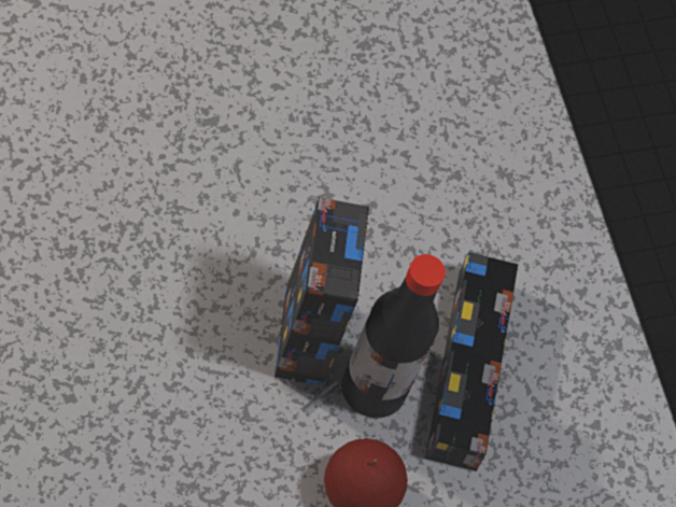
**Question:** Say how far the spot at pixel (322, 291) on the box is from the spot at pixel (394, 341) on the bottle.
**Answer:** 0.08 m

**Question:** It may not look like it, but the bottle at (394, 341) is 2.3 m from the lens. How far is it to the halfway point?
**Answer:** 1.15 m

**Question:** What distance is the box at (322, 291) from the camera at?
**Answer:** 2.28 m

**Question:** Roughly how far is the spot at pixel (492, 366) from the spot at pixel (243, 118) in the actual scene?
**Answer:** 0.34 m

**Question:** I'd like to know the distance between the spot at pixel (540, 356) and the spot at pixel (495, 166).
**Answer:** 0.2 m

